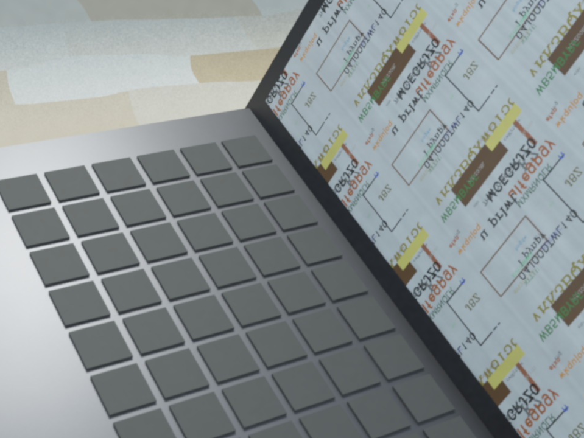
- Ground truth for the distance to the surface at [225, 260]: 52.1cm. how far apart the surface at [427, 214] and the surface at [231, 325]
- 11.1cm
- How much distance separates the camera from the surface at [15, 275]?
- 48.5cm
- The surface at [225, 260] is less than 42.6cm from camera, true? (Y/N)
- N
